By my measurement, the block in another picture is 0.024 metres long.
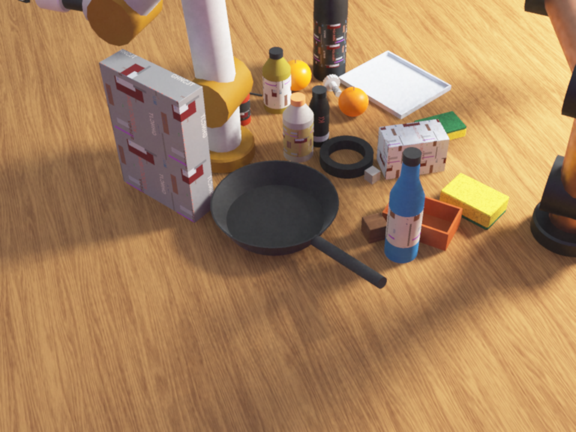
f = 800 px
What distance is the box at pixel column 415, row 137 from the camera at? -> 1.56 metres
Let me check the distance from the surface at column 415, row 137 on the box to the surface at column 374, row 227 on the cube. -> 0.23 metres
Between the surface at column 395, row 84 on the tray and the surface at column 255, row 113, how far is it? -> 0.33 metres
